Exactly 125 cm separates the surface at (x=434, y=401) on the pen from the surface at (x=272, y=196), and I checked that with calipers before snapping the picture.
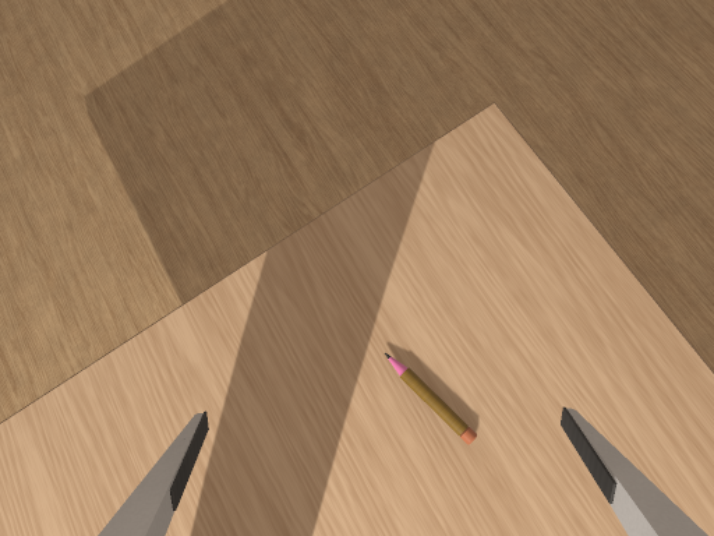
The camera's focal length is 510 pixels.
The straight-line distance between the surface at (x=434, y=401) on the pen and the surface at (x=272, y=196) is 125 cm.
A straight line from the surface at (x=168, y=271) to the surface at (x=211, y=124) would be 50 cm long.
